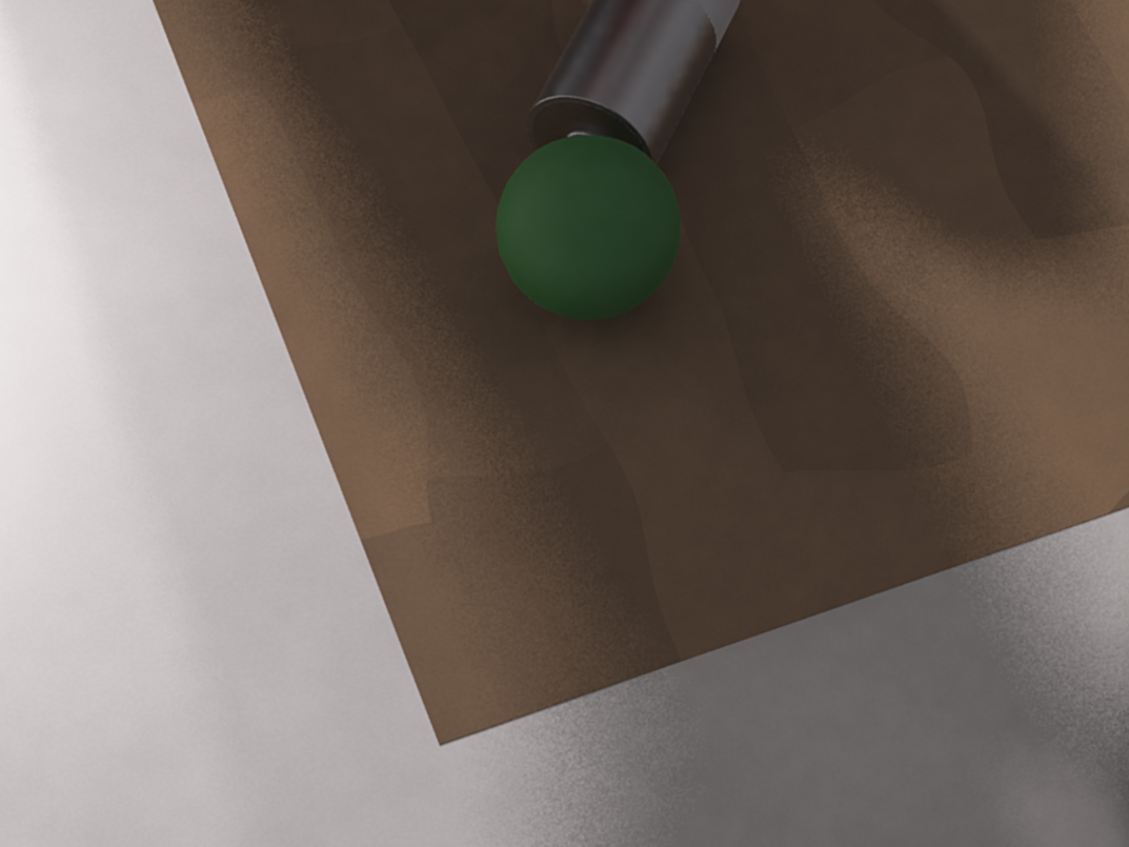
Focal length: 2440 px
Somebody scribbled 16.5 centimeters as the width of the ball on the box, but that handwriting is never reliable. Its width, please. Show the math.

Distance ~ 55.6 cm
Edge pixels: (496, 227), (680, 227)
Size in pixels = 680 - 496 = 184 px
Physical size = distance * size in pixels / focal length = 55.6 * 184 / 2440 = 4.2 cm
